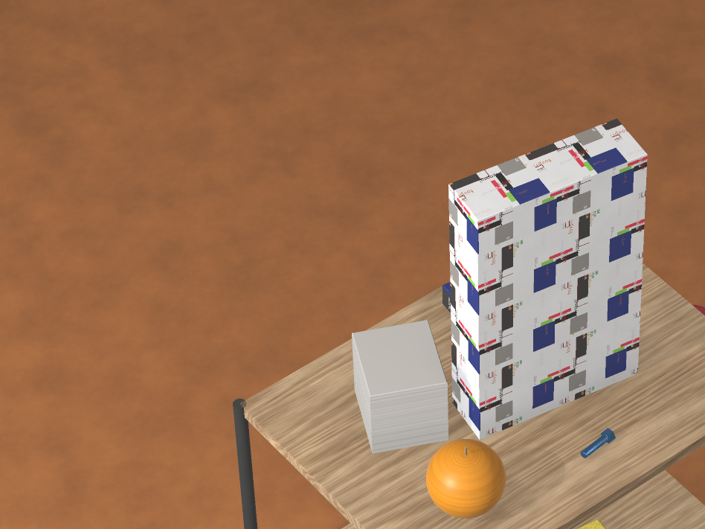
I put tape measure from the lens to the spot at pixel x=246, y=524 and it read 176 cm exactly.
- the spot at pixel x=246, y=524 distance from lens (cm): 176
